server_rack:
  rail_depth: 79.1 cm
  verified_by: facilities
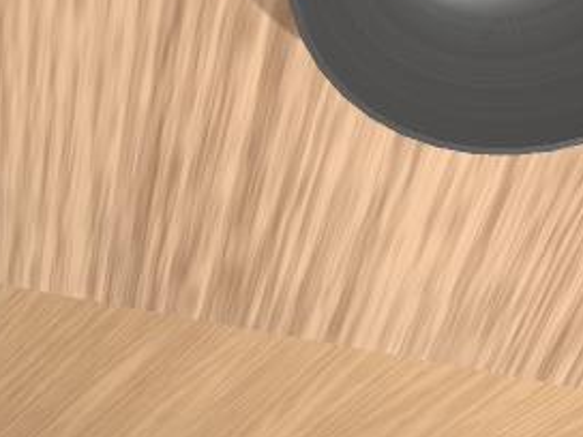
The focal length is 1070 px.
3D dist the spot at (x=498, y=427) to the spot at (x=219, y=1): 25.9 cm
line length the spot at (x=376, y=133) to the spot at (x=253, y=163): 5 cm
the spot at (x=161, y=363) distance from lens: 50.9 cm
